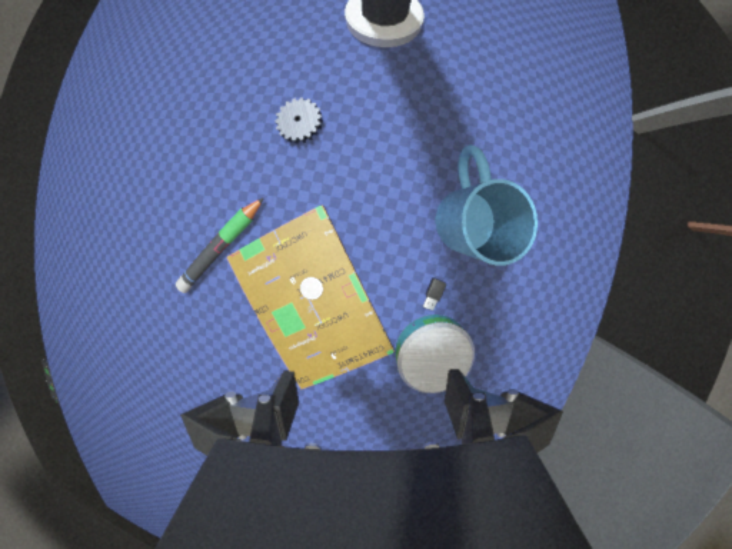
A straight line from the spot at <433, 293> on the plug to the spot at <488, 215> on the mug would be 104 mm long.
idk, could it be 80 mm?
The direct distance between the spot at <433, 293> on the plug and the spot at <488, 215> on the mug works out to 104 mm.
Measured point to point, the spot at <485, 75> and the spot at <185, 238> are 404 mm apart.
